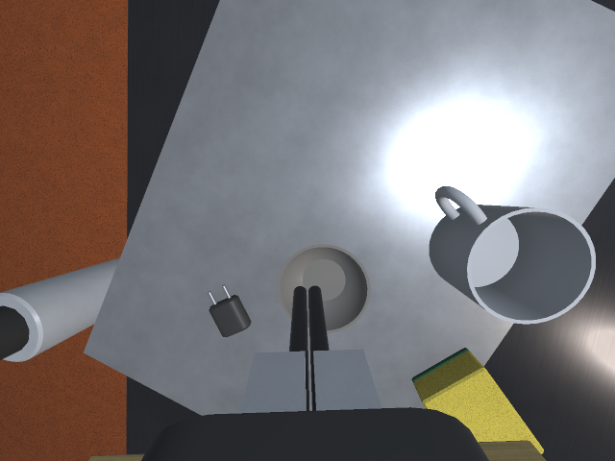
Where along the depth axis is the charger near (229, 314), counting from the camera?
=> about 28.6 centimeters
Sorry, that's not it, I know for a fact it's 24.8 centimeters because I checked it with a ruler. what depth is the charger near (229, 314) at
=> 24.8 centimeters
